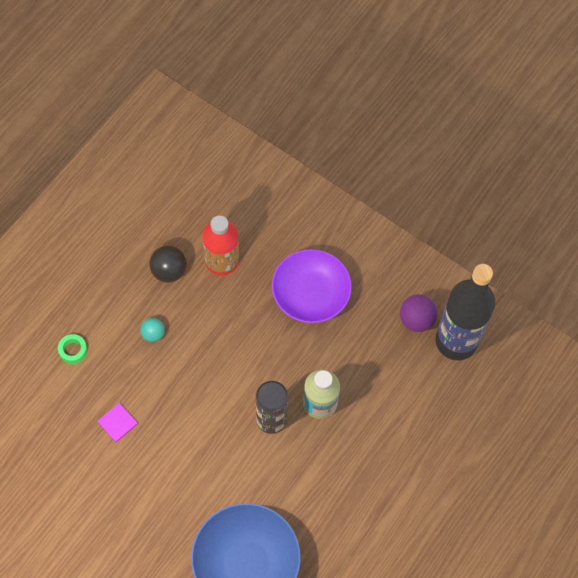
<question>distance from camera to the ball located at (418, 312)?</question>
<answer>Approx. 2.25m.</answer>
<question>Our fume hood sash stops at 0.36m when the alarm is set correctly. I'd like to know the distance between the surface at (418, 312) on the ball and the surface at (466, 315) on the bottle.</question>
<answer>Approx. 0.16m.</answer>
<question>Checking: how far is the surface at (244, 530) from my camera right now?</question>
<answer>Approx. 2.15m.</answer>
